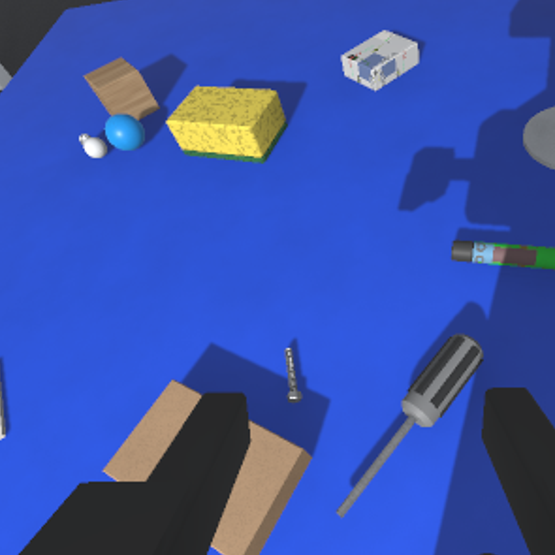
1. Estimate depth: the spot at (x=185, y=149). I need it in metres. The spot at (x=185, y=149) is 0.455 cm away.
Roughly 0.455 m. The 0.455 cm figure must have the wrong number or unit.
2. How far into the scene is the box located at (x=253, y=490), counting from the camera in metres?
It's 0.226 m away.
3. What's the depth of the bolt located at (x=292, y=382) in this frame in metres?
The bolt located at (x=292, y=382) sits about 0.272 m away.
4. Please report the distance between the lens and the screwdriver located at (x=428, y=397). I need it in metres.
I'd say 0.222 m.
